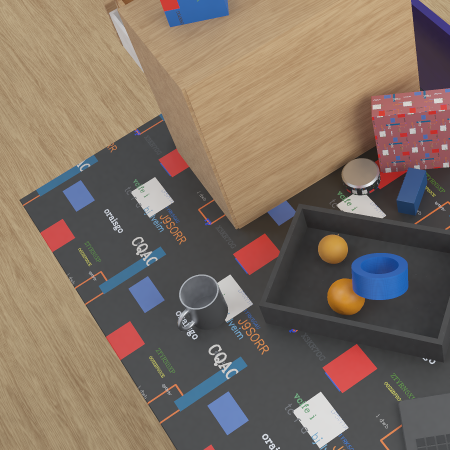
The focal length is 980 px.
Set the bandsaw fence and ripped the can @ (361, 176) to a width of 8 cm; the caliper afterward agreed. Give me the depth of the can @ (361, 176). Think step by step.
True size ≈ 8.0 cm (from the question)
Edge pixels: (342, 179), (379, 173)
Apparent size = √((379 − 342)² + (179 − 173)²) = 37 px
Depth = focal length × true size / apparent size = 980 × 8.0 / 37 = 211.9 cm
